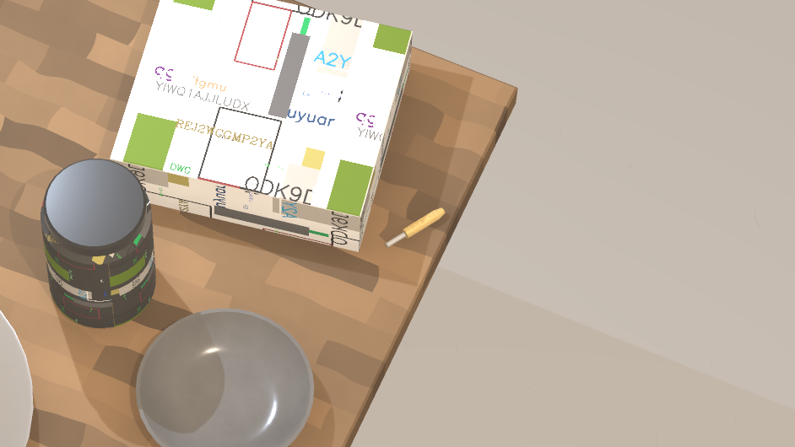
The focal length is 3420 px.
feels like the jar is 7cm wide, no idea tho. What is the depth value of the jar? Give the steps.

Actual size ≈ 8.2 cm
Endpoints: (44, 247), (153, 239)
Apparent size = √((153 - 44)² + (247 - 239)²) = 109 px
Distance = focal length · actual size / apparent size = 3420 · 8.2 / 109 = 257.3 cm
